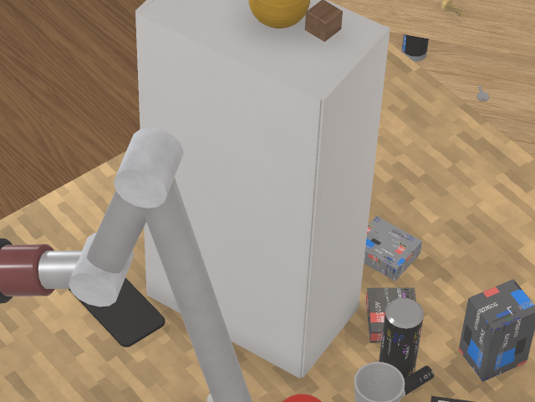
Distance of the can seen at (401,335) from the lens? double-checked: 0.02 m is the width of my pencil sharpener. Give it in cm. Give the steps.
Physical size: about 5.1 cm
Endpoints: (382, 334), (418, 340)
Apparent size = sqrt((418 - 382)^2 + (340 - 334)^2) = 36 px
Focal length: about 1660 px
Distance from the camera = focal length * physical size / apparent size = 1660 * 5.1 / 36 = 235.2 cm
